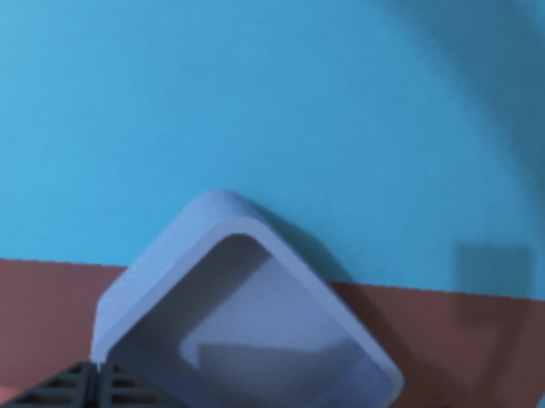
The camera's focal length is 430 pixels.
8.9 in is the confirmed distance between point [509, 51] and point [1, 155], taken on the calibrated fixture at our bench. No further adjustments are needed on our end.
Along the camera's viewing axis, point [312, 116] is 6.5 in out.
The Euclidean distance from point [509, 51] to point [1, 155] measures 8.9 in.
